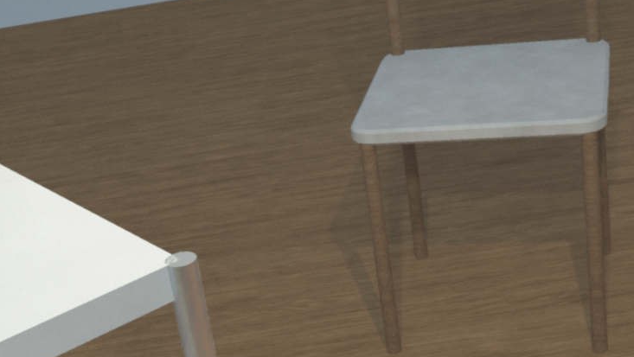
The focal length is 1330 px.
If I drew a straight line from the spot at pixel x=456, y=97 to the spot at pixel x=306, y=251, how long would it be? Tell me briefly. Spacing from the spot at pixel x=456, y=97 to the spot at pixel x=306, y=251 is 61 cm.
61 cm
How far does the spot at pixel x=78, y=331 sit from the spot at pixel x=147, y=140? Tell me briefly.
I get 297.4 cm.
